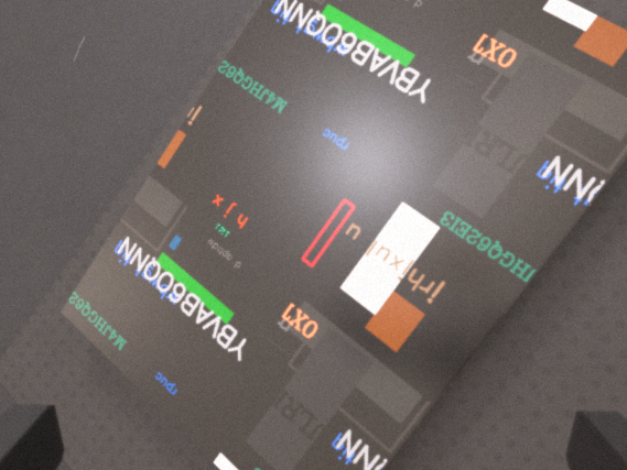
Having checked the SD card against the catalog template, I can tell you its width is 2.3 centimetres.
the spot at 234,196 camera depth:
21.3 centimetres.
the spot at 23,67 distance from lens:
28.1 centimetres.
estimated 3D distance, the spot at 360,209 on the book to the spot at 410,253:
2.7 centimetres.
